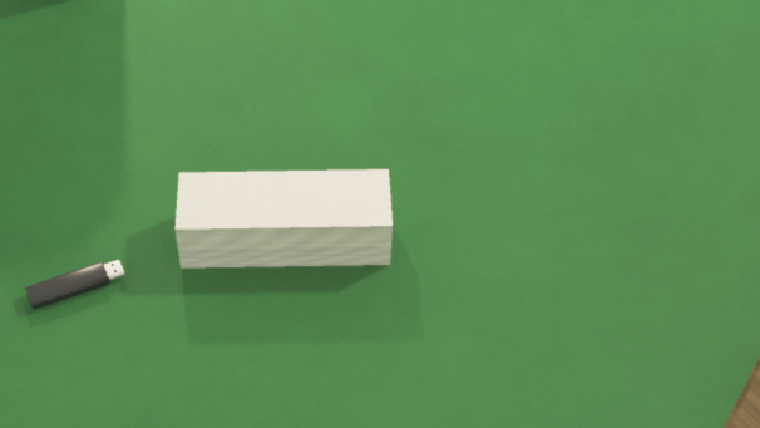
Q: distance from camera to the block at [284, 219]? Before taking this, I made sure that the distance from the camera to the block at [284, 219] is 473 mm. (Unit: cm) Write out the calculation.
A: Depth: about 47.3 cm (from the question)
So the depth is 47.3 cm.
